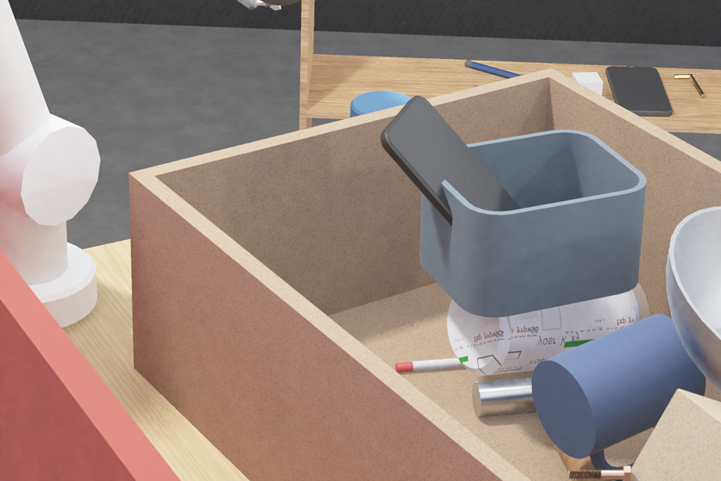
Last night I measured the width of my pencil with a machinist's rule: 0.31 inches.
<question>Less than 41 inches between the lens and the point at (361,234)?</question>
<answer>No</answer>
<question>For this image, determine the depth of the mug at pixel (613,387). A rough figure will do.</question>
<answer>Somewhere near 51 inches.</answer>
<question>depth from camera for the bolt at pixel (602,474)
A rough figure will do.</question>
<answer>The depth is 48 inches.</answer>
